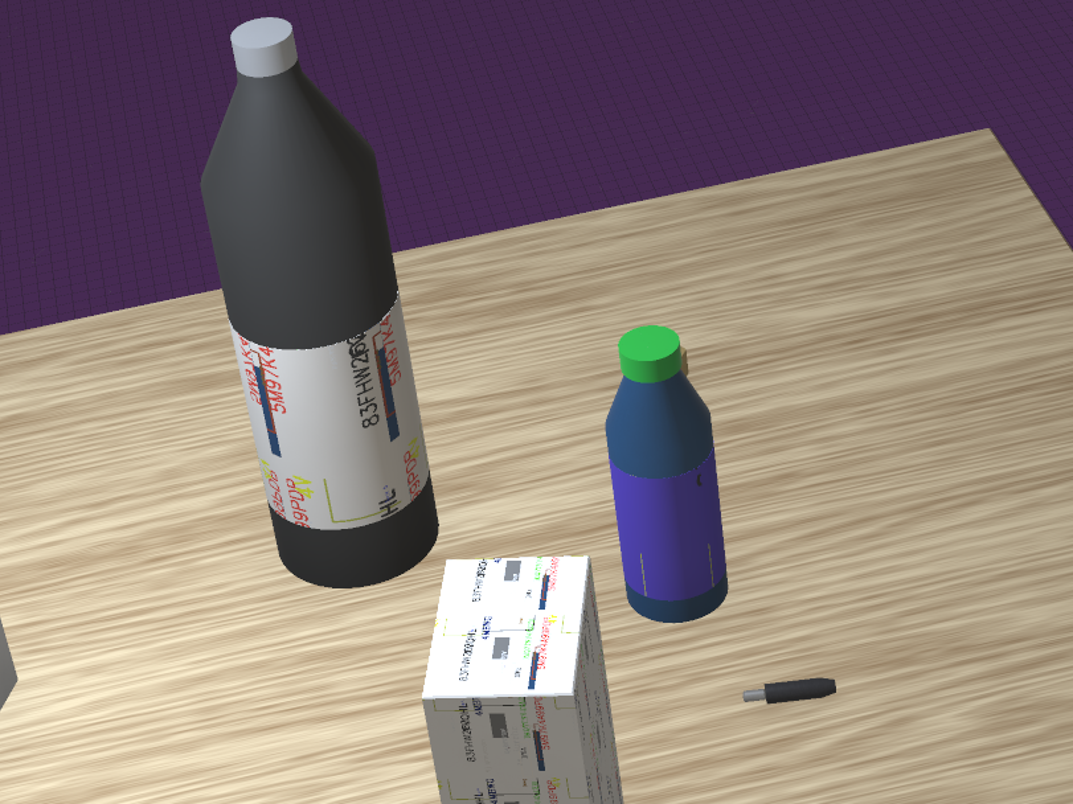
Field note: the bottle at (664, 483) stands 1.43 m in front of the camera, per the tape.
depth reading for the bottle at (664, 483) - 1.43 m
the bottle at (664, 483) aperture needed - 0.05 m
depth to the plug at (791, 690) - 1.42 m
